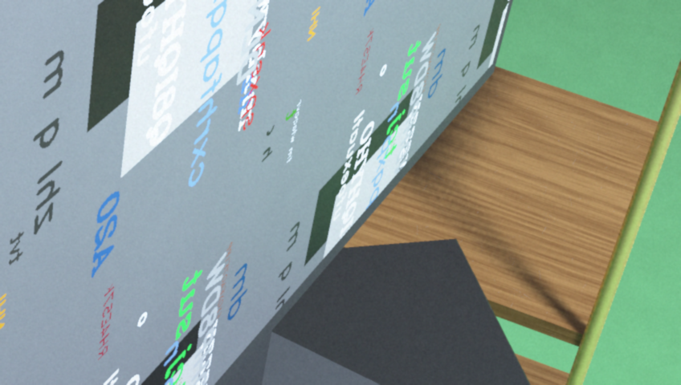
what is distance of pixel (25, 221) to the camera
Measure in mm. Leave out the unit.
469
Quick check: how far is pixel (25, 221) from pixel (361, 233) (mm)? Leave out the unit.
838
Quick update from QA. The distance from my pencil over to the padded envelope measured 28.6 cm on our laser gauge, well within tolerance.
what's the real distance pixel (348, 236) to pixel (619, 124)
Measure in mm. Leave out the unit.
724
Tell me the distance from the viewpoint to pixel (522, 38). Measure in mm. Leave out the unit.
2756
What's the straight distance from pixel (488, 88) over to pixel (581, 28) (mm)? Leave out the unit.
1370
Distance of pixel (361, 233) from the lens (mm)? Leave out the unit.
1300
